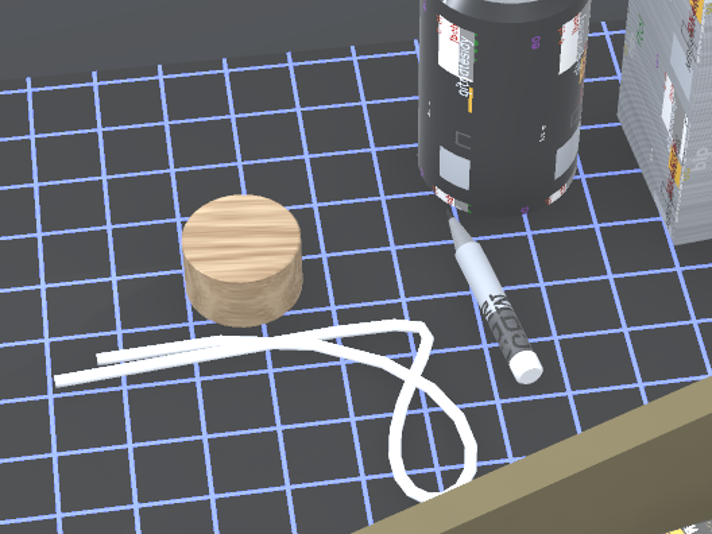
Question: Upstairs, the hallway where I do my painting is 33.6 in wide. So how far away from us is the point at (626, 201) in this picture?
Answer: Approximately 35.8 in

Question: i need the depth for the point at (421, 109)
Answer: Approximately 35 in

